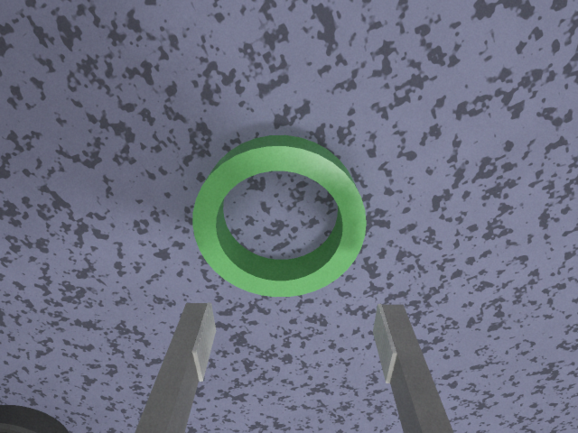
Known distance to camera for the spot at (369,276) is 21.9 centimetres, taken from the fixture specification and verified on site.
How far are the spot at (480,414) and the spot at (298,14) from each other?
A straight line from the spot at (480,414) to the spot at (298,14) would be 34.7 centimetres long.
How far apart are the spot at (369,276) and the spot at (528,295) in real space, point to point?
The distance from the spot at (369,276) to the spot at (528,295) is 11.3 centimetres.
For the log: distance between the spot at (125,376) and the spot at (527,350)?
Between the spot at (125,376) and the spot at (527,350), the distance is 32.1 centimetres.
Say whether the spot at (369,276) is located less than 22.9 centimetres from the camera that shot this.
Yes.
